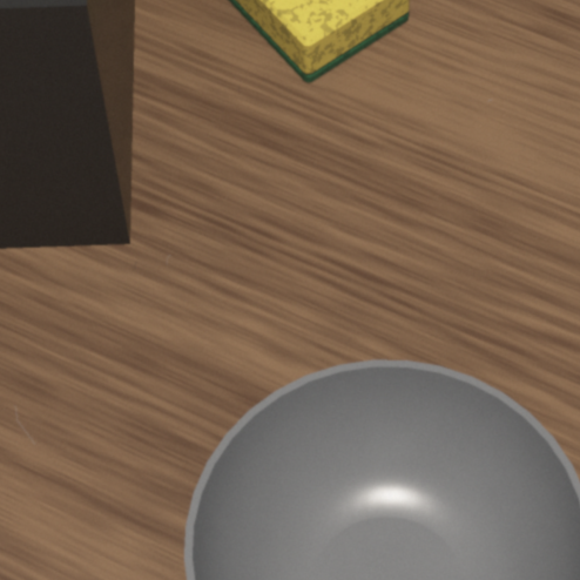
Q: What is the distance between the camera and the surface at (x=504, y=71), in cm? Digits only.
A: 91.6
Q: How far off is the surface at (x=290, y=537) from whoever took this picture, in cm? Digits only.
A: 80.3
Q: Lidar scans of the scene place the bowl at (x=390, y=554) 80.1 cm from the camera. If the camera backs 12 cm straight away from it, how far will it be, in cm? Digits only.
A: 92.1
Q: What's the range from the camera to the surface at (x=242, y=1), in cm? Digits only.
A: 92.3
